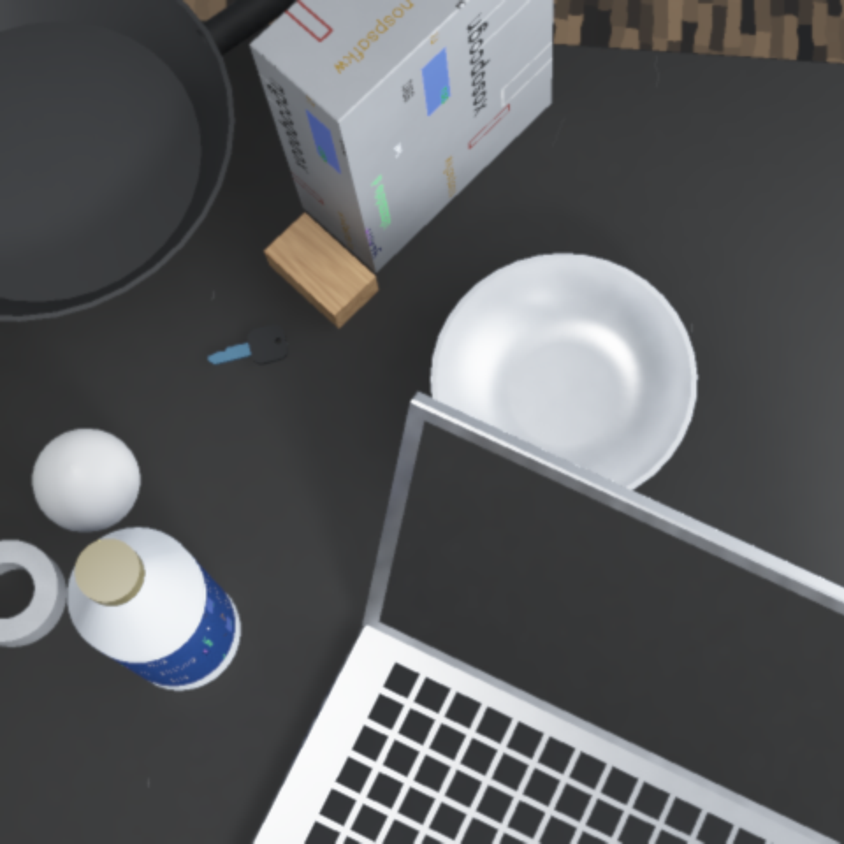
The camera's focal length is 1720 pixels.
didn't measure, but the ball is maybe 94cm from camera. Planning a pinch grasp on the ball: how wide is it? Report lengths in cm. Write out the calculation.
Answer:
Distance ~ 95.0 cm
Opposite edges: (34, 480), (138, 480)
Apparent size = 138 - 34 = 104 px
Physical size = distance * apparent size / focal length = 95.0 * 104 / 1720 = 5.7 cm
